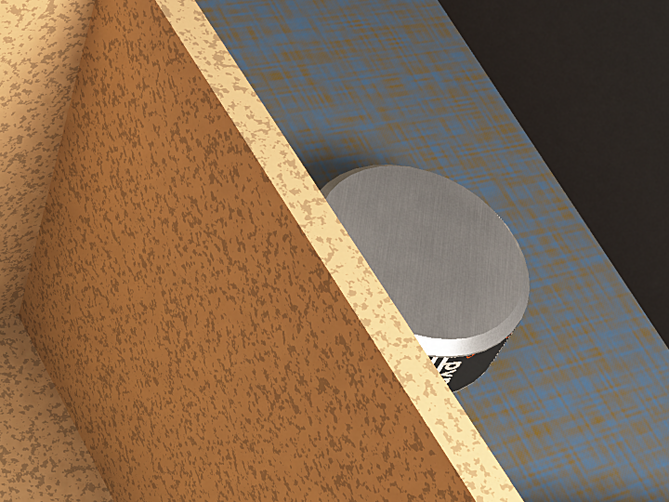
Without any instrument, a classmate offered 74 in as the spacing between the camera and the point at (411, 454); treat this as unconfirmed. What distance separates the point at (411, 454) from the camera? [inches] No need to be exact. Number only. 12
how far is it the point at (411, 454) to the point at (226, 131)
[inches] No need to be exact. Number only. 3
